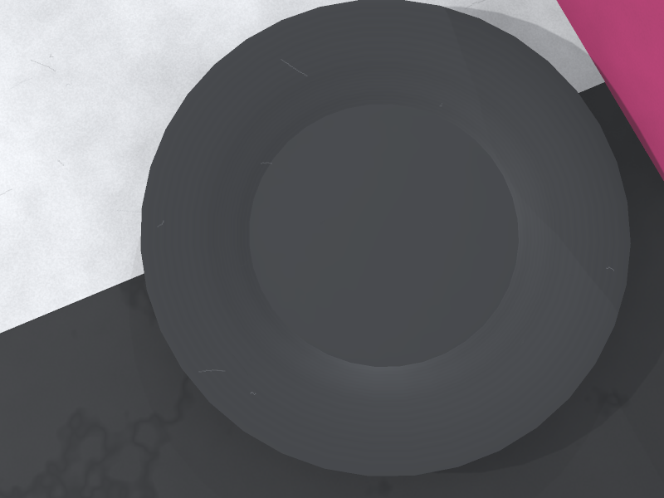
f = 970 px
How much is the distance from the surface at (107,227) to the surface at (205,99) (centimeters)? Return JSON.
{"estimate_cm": 6.2}
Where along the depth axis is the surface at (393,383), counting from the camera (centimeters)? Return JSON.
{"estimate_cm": 35.4}
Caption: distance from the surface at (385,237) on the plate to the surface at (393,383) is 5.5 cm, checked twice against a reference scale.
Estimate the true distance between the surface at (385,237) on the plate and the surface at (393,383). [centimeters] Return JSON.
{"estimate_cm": 5.5}
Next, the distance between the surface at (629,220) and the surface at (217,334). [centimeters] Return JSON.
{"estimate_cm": 16.2}
